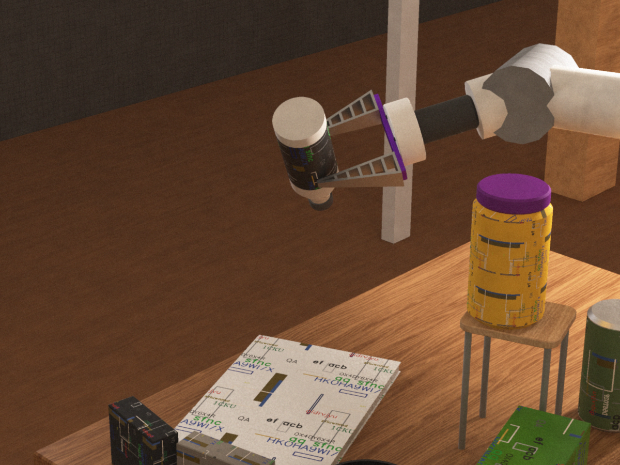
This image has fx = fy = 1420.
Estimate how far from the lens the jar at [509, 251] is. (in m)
About 1.3 m
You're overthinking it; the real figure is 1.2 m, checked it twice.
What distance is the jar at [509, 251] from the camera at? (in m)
1.2 m
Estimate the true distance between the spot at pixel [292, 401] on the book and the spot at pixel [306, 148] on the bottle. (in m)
About 0.28 m
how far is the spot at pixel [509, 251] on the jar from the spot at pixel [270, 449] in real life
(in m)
About 0.28 m
